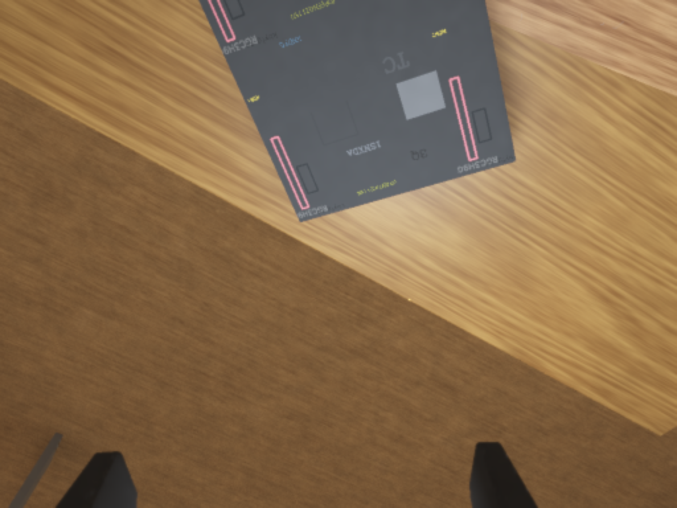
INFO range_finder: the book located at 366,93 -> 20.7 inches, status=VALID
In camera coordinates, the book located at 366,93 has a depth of 20.7 inches.
